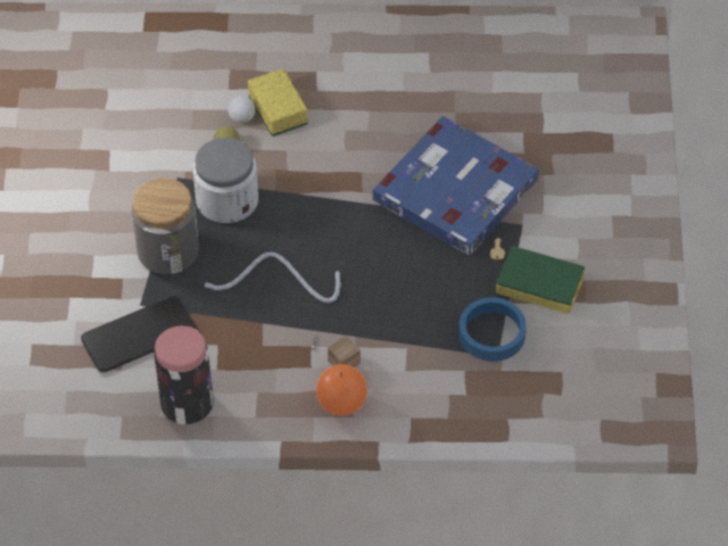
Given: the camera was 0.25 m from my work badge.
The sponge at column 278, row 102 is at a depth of 3.7 m.
